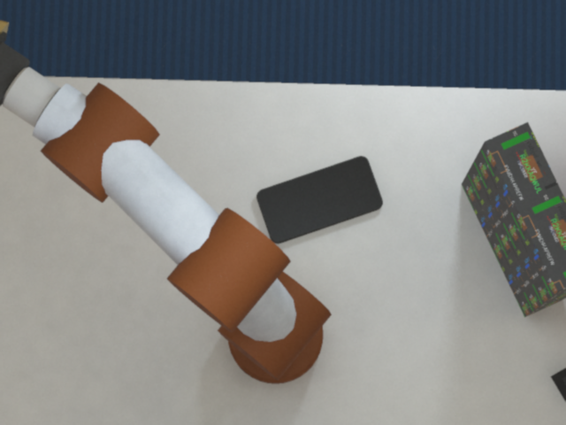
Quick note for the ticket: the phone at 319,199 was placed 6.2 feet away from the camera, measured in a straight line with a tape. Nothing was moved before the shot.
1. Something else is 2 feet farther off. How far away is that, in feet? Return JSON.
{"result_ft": 8.2}
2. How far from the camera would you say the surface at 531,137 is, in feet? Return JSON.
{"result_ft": 5.5}
